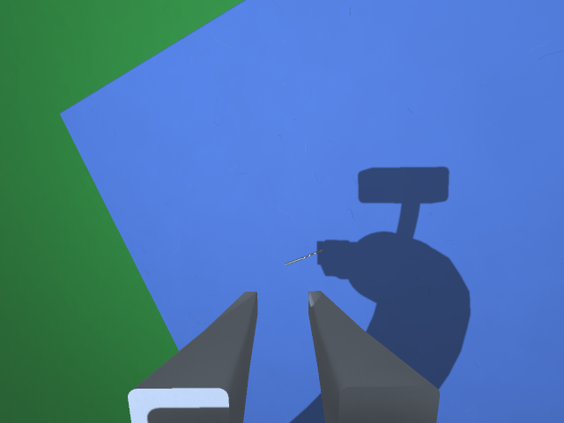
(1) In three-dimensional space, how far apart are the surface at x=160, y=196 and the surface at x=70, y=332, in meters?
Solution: 2.182
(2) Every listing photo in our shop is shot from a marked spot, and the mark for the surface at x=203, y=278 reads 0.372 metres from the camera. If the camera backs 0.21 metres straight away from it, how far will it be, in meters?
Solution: 0.582
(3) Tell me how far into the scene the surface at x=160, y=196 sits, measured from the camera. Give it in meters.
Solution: 0.351
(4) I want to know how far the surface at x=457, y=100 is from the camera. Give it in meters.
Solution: 0.249
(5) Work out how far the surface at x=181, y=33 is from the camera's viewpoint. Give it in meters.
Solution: 1.097
